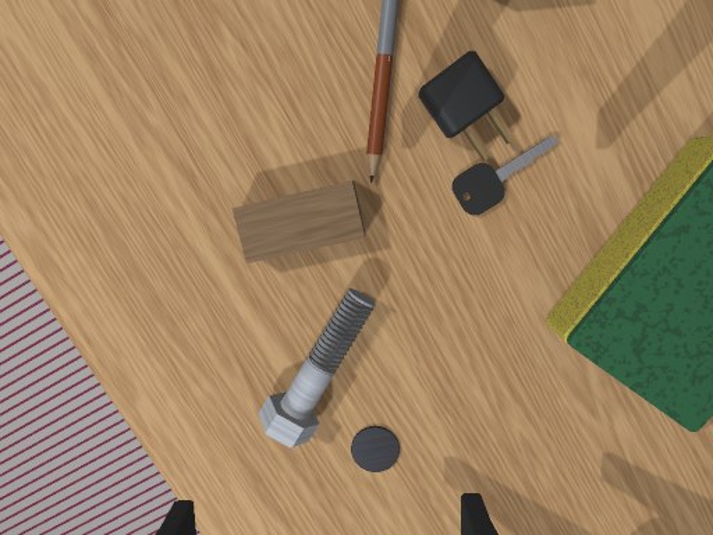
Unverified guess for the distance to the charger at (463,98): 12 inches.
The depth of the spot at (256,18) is 9.5 inches.
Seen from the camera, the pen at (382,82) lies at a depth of 9.3 inches.
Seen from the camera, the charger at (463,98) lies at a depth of 8.8 inches.
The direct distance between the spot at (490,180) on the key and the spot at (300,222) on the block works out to 3.6 inches.
